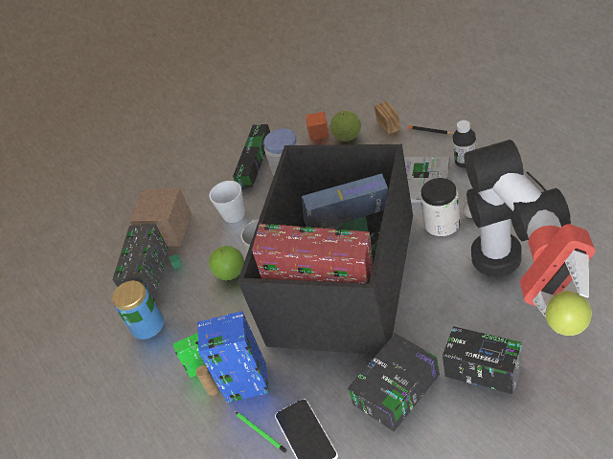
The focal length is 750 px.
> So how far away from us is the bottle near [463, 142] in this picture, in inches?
It's 68.7 inches away.
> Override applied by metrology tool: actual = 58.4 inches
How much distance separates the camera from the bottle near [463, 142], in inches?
The stated value is 58.4 inches.
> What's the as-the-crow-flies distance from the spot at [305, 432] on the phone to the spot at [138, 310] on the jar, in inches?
14.8 inches
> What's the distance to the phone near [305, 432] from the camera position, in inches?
The camera is 47.2 inches from the phone near [305, 432].
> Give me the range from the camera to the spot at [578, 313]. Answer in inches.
The camera is 38.5 inches from the spot at [578, 313].
